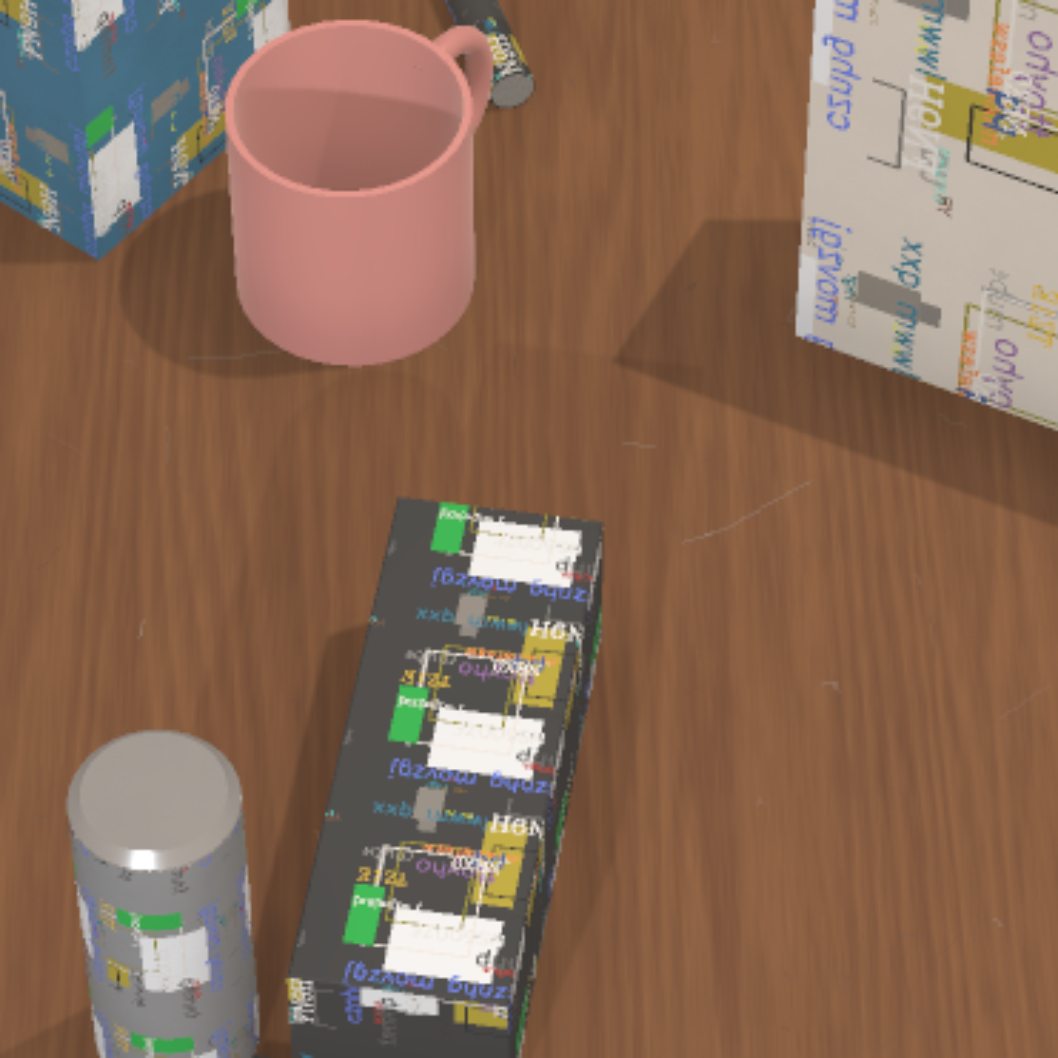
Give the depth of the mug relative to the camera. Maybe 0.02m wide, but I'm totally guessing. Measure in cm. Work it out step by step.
True span ≈ 8.5 cm
Edge pixels: (232, 192), (471, 192)
Span in pixels = 471 - 232 = 239 px
Focal length ≈ 4960 px
Distance = focal length × true span / span in pixels = 4960 × 8.5 / 239 = 176.4 cm
